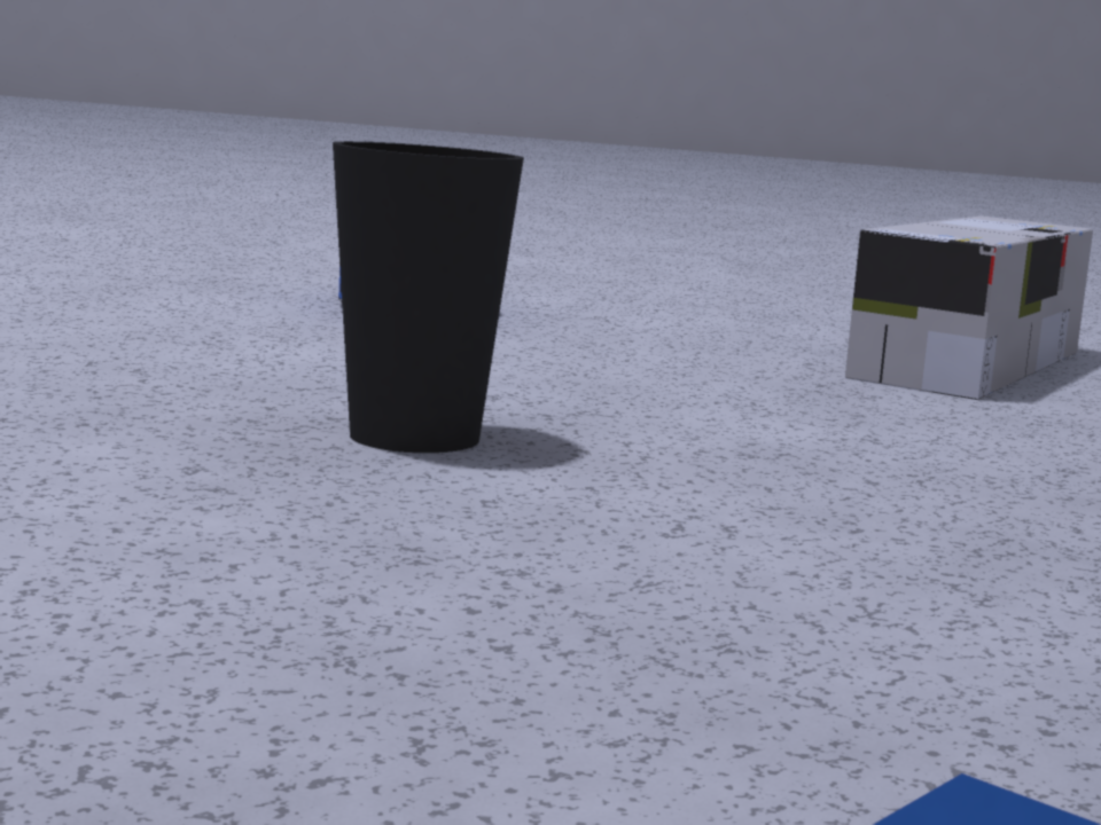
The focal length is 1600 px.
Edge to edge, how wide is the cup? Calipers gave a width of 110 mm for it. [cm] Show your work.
True size ≈ 11.0 cm (as stated)
So the width is 11.0 cm.
